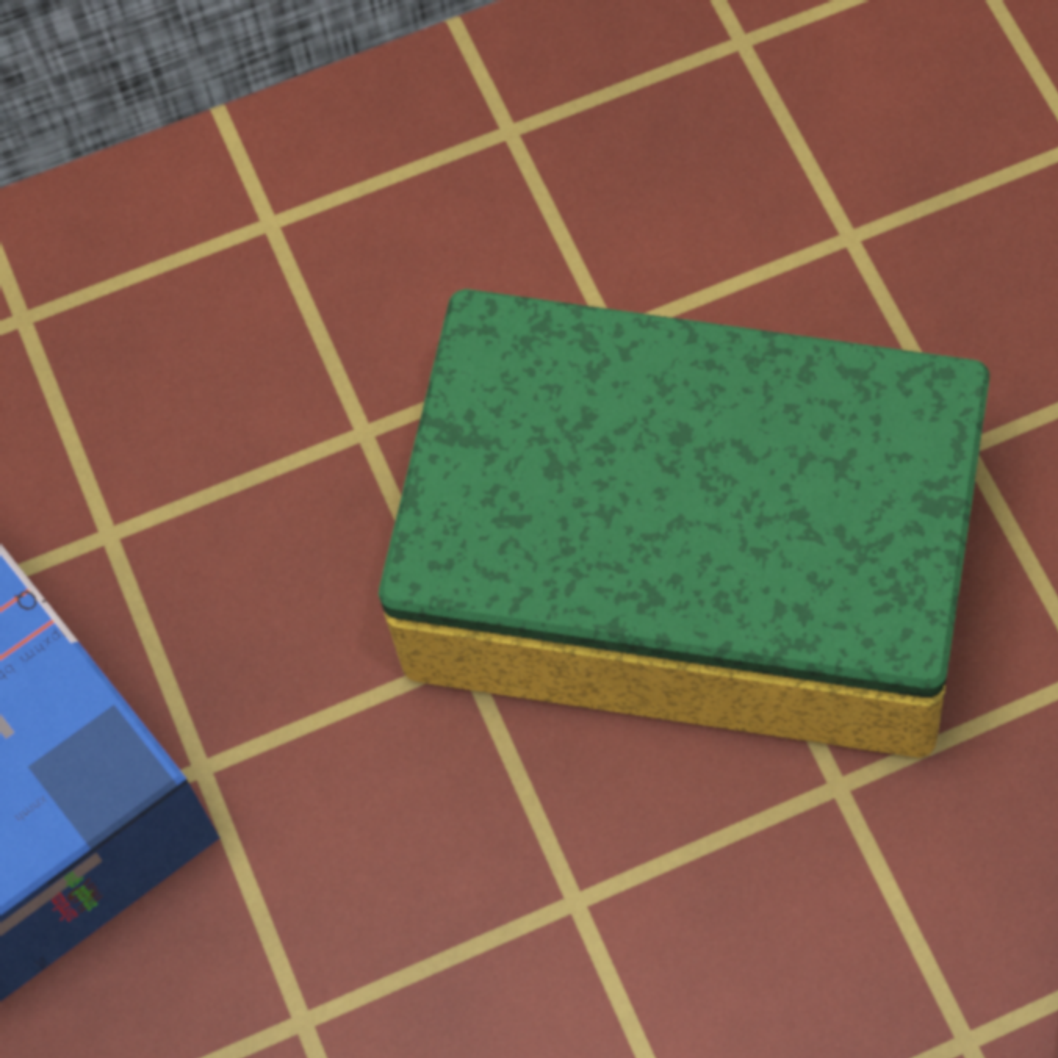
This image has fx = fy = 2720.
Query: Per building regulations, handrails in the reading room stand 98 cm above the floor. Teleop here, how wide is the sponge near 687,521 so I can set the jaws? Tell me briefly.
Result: The width across the sponge near 687,521 works out to 8.5 cm.
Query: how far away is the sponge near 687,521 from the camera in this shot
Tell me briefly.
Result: The sponge near 687,521 sits 41 cm from the camera.
